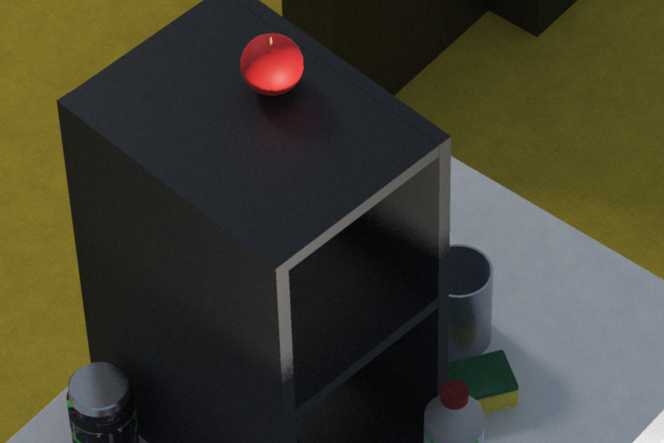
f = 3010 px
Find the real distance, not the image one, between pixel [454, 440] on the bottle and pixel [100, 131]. about 0.53 m
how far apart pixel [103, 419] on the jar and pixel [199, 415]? about 0.11 m
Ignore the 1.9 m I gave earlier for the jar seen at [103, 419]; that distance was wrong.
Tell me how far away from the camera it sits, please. about 3.21 m
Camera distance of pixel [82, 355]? about 4.27 m
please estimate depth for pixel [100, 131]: about 2.97 m
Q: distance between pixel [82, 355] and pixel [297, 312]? about 1.21 m
